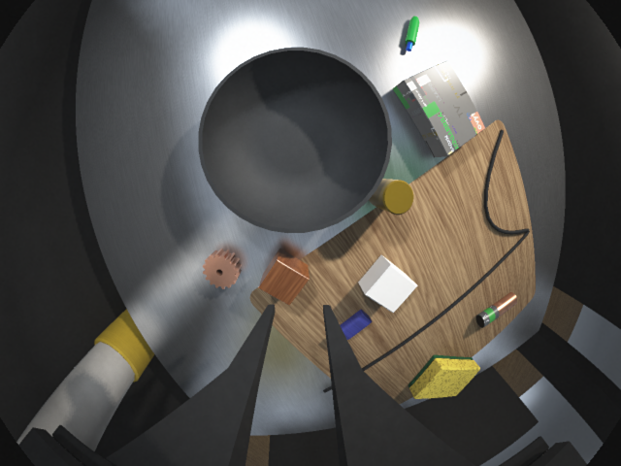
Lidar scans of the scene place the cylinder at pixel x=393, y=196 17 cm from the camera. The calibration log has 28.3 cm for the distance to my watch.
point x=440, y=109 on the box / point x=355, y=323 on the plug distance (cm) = 24.2
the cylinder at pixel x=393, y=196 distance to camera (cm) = 17
